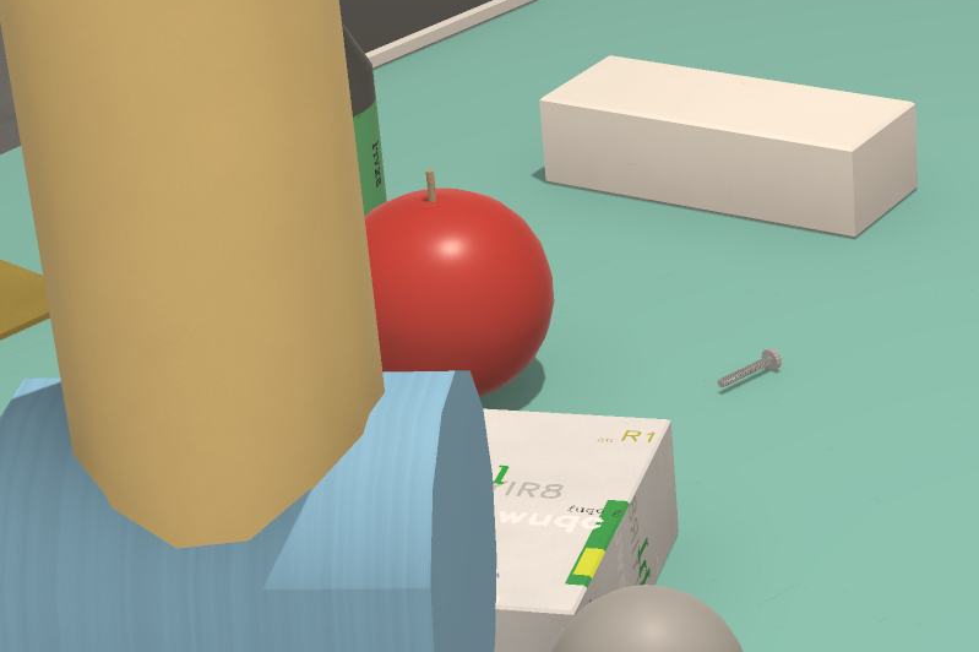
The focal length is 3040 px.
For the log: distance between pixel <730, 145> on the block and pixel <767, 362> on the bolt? Roughly 129mm.
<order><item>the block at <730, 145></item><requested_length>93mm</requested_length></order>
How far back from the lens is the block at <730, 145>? Roughly 1082mm.
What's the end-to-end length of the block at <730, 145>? Roughly 140mm.
